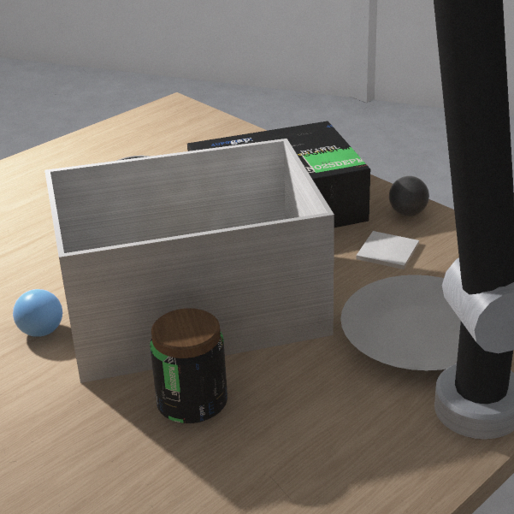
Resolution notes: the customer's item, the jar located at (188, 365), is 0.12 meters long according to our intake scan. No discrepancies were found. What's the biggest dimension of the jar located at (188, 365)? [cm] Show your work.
True span ~ 12.0 cm (as stated)
There's nothing to calculate: the length is 12.0 cm.
